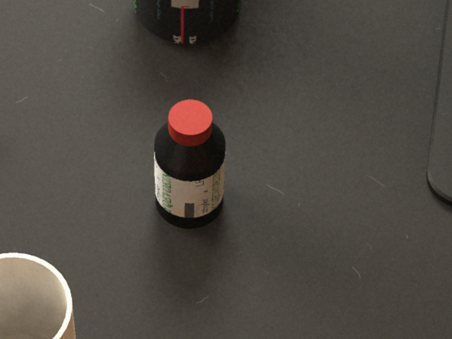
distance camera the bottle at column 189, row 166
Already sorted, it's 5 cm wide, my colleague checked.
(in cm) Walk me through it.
Actual size: about 5.0 cm (from the question)
Opposite edges: (154, 164), (224, 164)
Apparent size = 224 - 154 = 70 px
Focal length: about 1580 px
Distance = focal length * actual size / apparent size = 1580 * 5.0 / 70 = 112.9 cm
